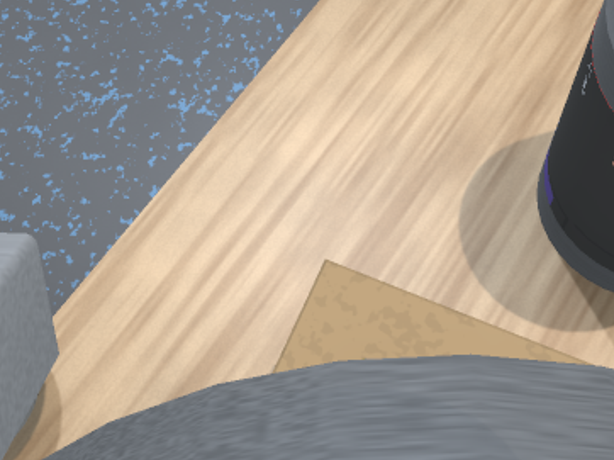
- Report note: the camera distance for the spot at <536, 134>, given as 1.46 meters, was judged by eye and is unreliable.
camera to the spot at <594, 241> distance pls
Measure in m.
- 0.218 meters
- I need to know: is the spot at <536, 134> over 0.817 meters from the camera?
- nope
